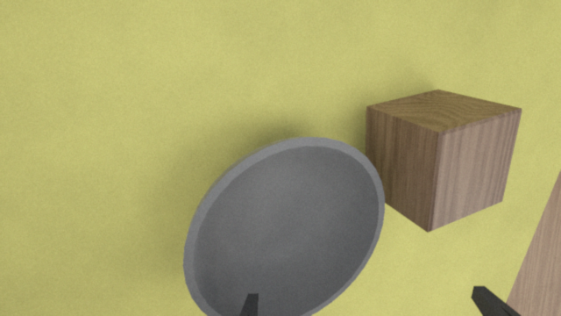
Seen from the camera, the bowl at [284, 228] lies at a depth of 146 mm.
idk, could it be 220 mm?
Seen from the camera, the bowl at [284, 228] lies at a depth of 146 mm.
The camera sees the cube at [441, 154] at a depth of 115 mm.
